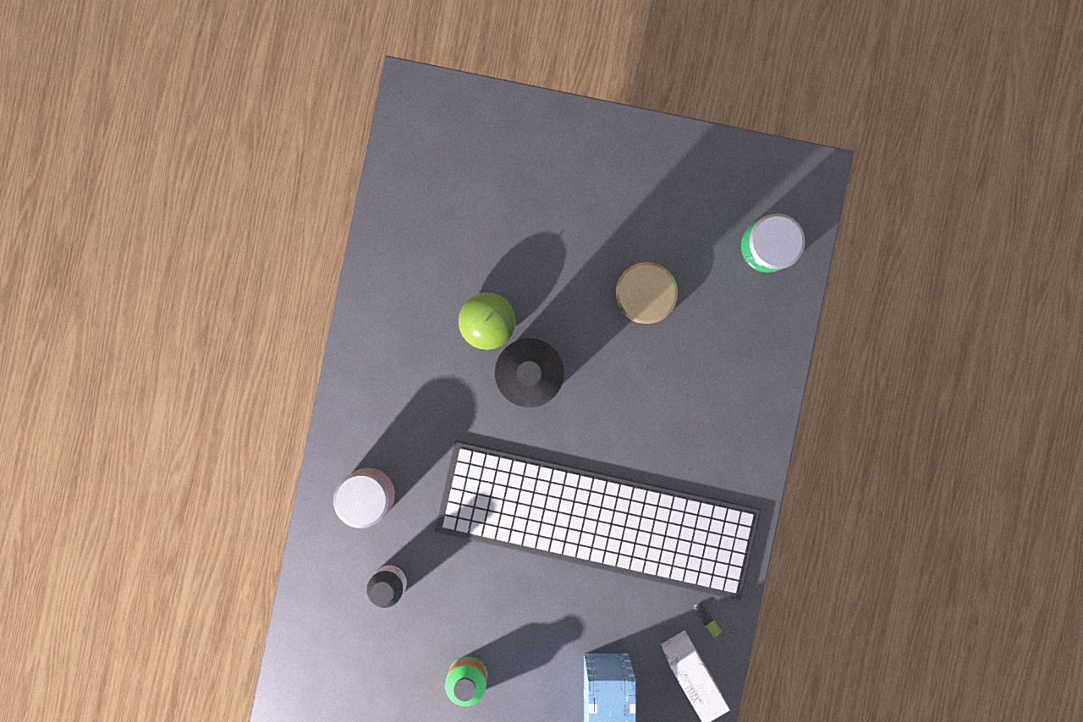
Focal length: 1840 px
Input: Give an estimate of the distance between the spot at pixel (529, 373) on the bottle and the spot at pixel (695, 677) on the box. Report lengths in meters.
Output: about 0.46 metres
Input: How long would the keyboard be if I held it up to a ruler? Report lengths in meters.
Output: about 0.43 metres
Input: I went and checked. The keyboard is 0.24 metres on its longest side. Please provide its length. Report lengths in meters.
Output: 0.24 metres
